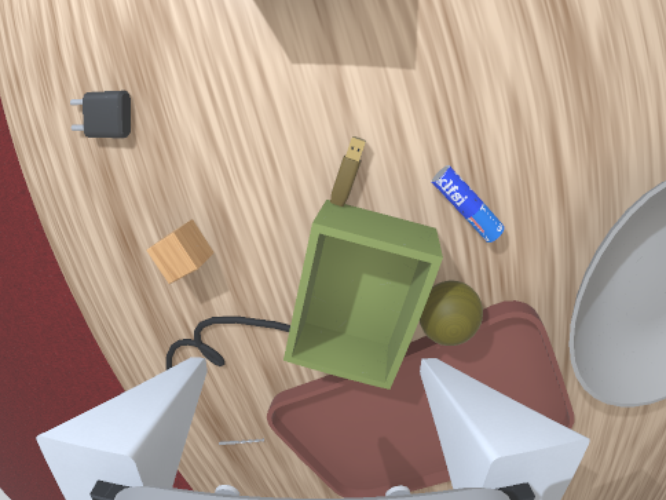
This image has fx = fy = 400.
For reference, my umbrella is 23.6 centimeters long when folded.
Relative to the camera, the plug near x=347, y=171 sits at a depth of 22.2 centimeters.
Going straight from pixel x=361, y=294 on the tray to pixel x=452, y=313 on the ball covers 6.5 centimeters.
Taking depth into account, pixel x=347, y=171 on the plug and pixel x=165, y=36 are 14.5 centimeters apart.
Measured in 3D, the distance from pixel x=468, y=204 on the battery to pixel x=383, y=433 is 20.3 centimeters.
